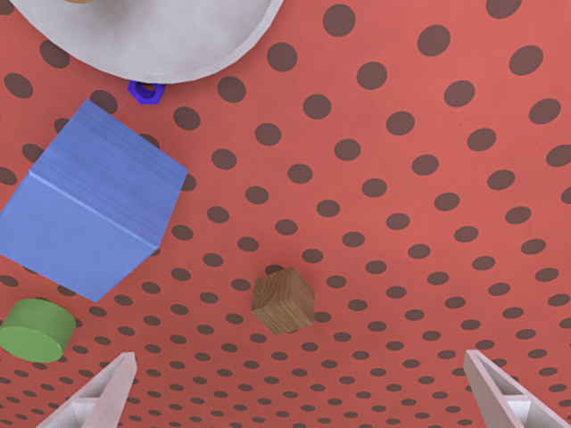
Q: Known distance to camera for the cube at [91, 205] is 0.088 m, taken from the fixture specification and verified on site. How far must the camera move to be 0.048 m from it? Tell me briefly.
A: That would be 0.04 m.
